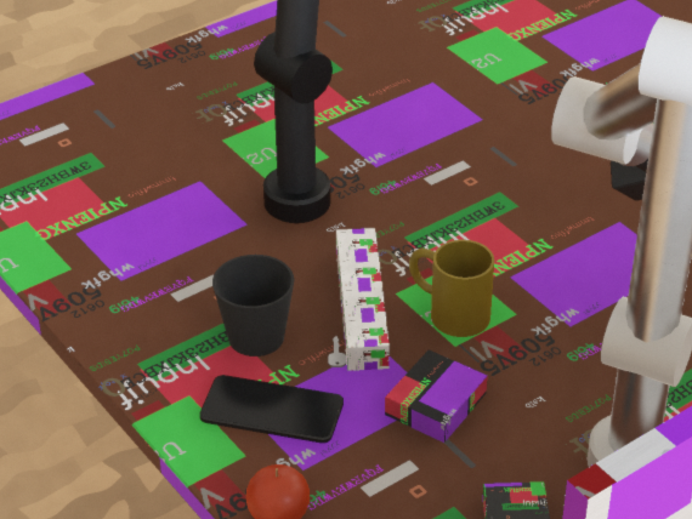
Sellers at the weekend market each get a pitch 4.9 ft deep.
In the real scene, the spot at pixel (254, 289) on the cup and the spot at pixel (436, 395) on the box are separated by 0.8 ft, point to point.
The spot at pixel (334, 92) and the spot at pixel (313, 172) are 0.8 ft apart.
